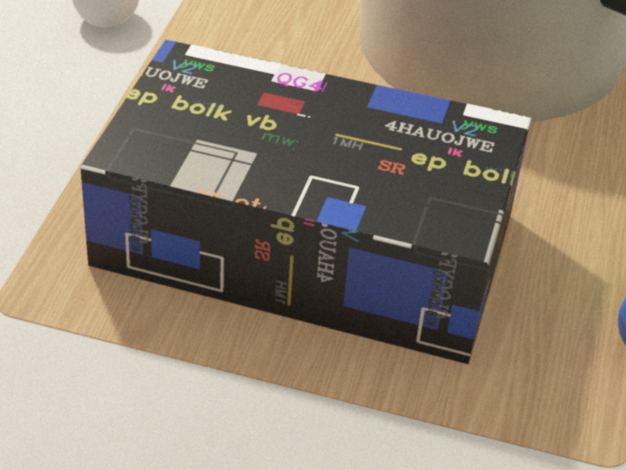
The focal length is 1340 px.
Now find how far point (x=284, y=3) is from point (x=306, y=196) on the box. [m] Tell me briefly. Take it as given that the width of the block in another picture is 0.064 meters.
Looks like 0.272 meters.
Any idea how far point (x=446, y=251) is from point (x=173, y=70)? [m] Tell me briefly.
Somewhere around 0.184 meters.
